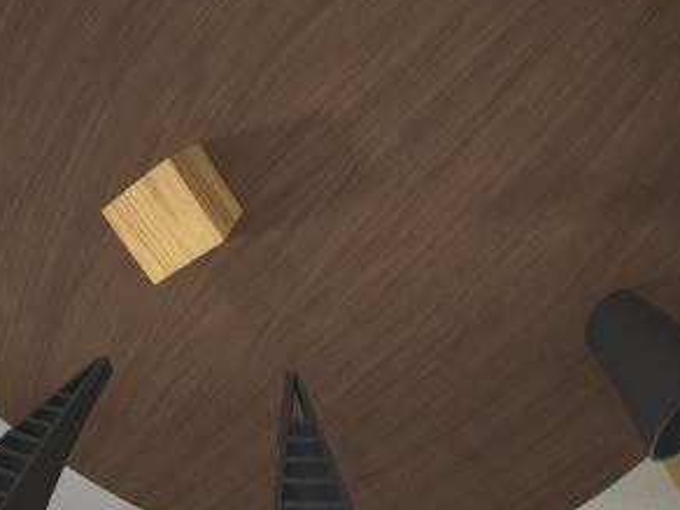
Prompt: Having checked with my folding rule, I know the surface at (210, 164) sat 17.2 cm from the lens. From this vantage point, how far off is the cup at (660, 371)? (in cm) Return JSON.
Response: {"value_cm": 14.5}

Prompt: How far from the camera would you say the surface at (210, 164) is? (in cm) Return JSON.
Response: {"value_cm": 17.2}

